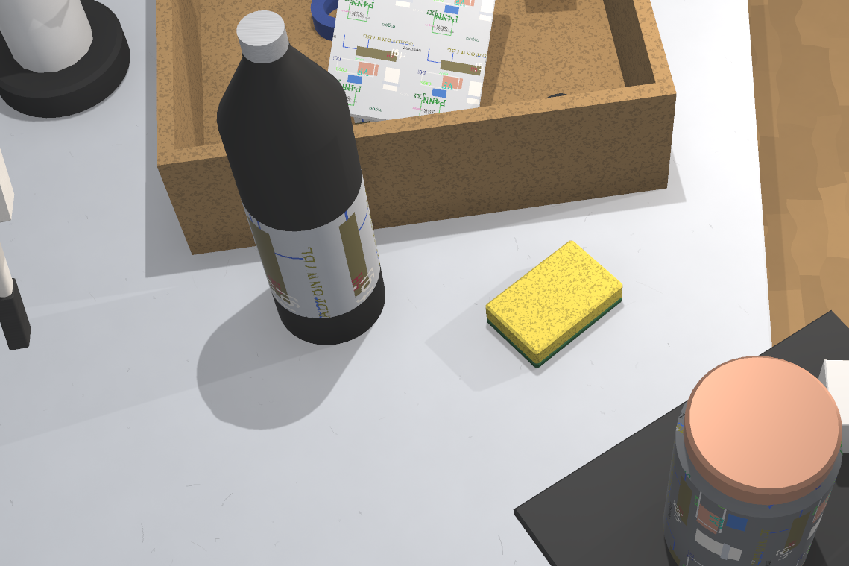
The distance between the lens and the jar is 61 cm.
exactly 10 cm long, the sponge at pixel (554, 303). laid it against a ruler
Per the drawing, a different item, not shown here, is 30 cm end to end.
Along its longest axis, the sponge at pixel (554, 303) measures 10 cm.
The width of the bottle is 9 cm.
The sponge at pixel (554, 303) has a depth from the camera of 111 cm.
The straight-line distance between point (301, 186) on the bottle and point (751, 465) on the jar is 43 cm.
